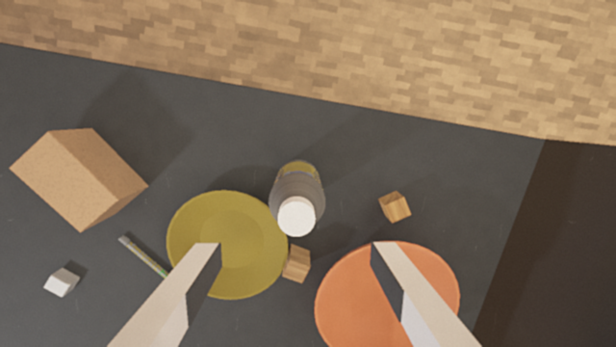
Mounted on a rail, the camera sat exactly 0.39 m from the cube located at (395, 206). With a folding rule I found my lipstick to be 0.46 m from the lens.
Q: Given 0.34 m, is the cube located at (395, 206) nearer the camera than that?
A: Nope.
